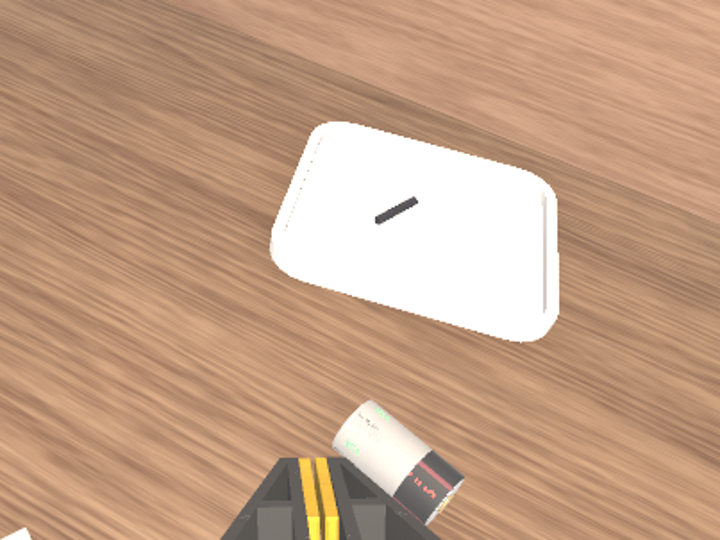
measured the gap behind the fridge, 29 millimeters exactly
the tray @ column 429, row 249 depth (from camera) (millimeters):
516
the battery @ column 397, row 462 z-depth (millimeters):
353
